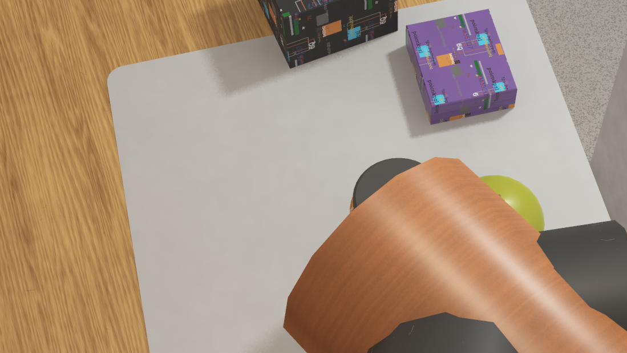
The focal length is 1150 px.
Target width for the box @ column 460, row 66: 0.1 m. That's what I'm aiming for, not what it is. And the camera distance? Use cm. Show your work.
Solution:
Physical size ~ 7.5 cm
Opposite edges: (415, 75), (505, 56)
Size in the image = sqrt((505 - 415)**2 + (75 - 56)**2) = 92 px
Depth = focal length * physical size / size in the image = 1150 * 7.5 / 92 = 93.8 cm
